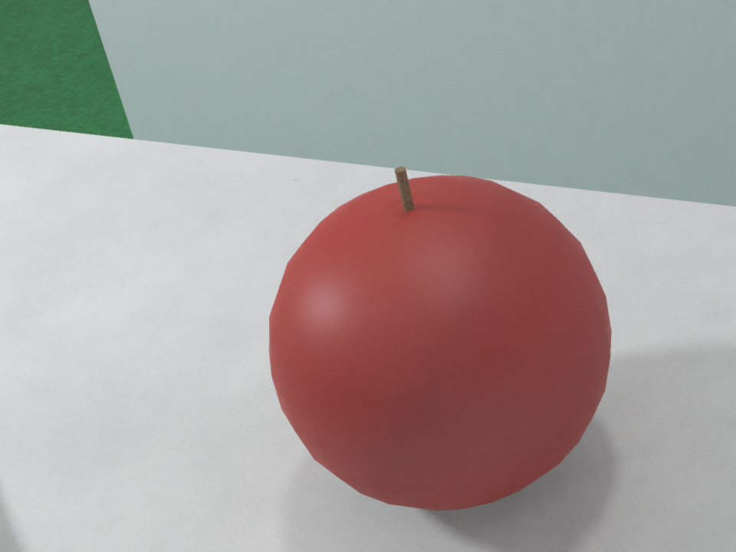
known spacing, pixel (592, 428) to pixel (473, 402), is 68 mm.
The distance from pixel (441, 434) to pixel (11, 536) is 132 mm.
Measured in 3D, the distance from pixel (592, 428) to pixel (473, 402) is 68 mm.
